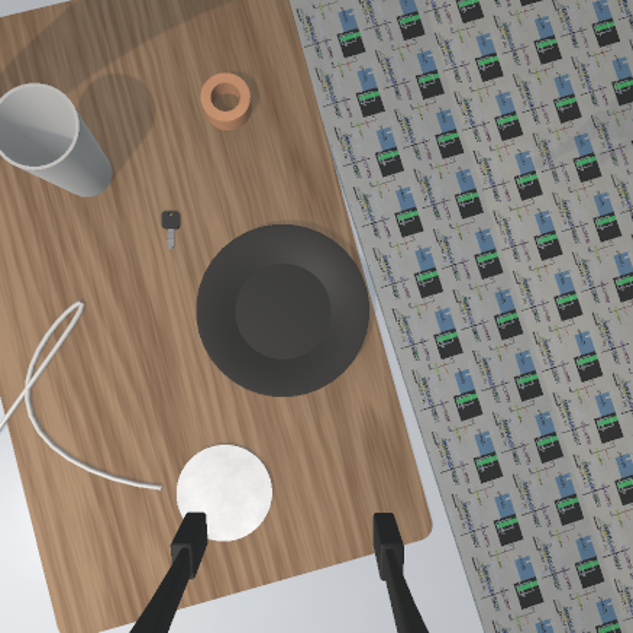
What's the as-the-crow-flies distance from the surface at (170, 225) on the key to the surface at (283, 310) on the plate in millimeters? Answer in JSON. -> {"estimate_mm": 157}
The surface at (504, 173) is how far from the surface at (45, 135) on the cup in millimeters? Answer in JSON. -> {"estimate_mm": 1327}
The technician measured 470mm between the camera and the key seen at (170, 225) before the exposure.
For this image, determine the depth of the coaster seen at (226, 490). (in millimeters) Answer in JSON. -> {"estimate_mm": 448}
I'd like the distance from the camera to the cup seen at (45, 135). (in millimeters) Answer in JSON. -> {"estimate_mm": 429}
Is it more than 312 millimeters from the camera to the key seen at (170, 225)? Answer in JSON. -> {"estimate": true}
